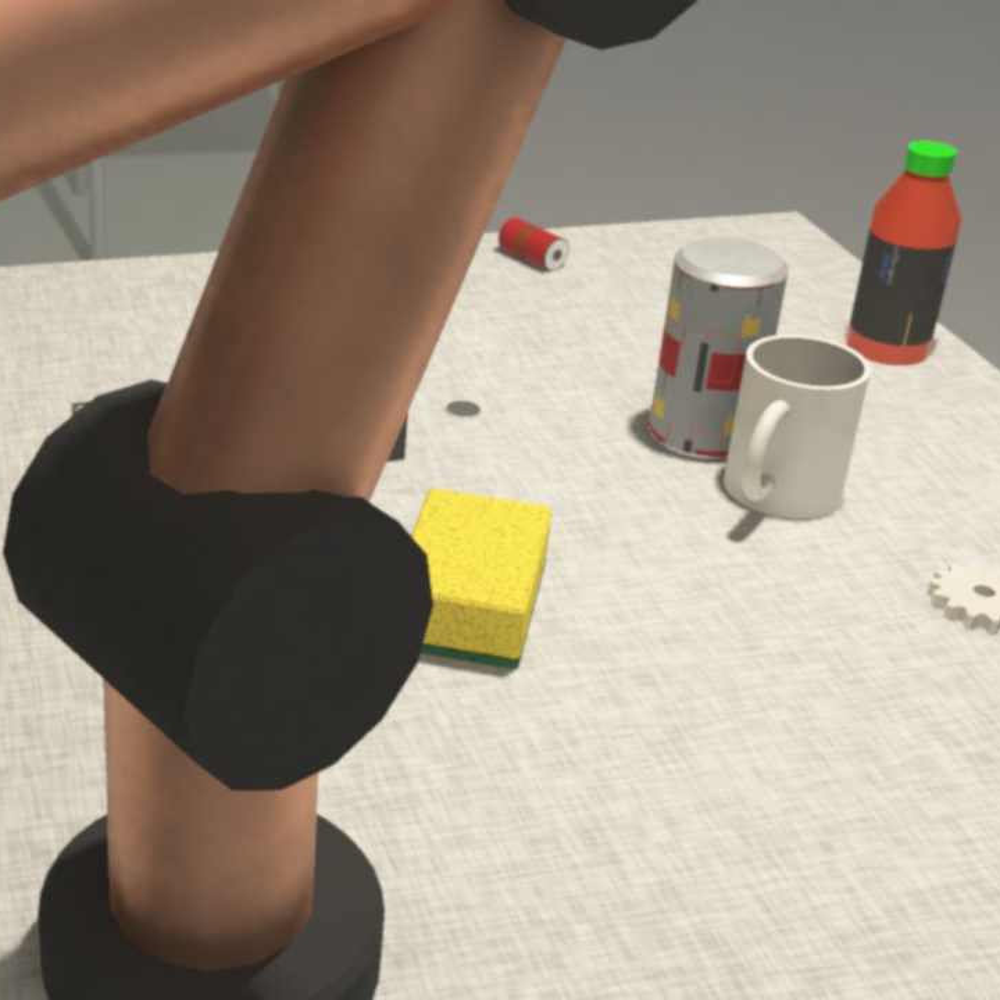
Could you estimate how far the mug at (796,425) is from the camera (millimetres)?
The depth is 982 mm.
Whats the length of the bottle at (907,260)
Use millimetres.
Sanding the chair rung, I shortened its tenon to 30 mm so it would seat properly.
Maybe 149 mm.
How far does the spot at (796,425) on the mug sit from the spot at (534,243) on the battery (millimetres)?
roughly 366 mm
